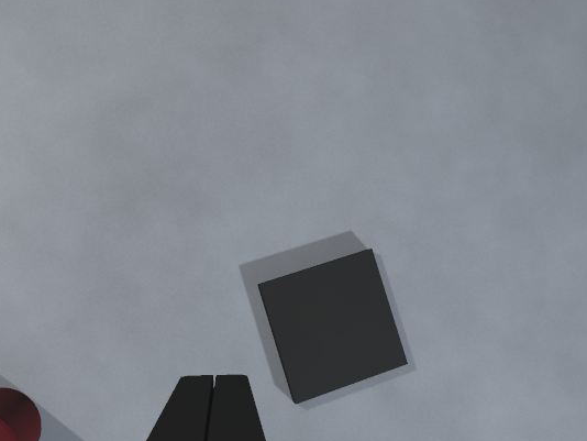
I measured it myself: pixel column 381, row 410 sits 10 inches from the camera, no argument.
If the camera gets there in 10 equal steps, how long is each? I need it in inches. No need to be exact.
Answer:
1 inch
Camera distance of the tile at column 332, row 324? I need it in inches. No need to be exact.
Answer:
10 inches
